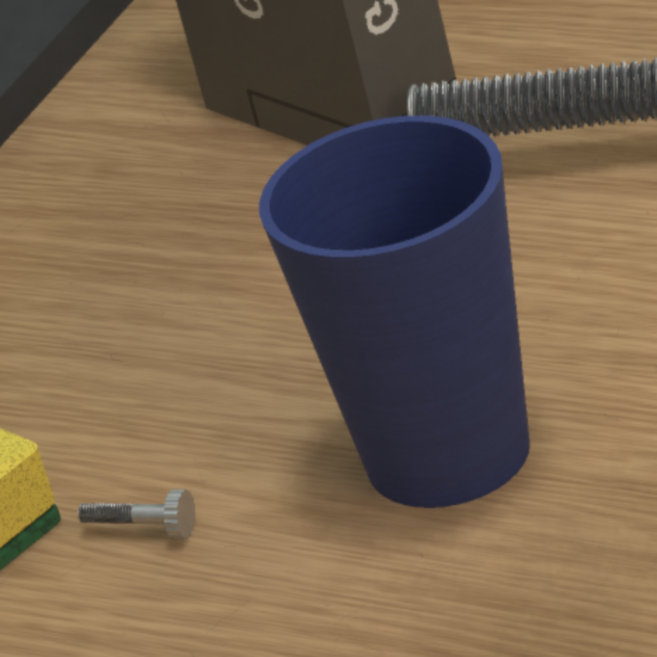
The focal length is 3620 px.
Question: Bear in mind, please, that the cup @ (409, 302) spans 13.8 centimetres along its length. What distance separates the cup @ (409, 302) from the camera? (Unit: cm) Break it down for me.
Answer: True size = 13.8 cm (from the question)
Edges: (374, 122), (412, 506)
Apparent size = √((412 − 374)² + (506 − 122)²) = 386 px
Distance = focal length × true size ÷ apparent size = 3620 × 13.8 ÷ 386 = 129.4 cm
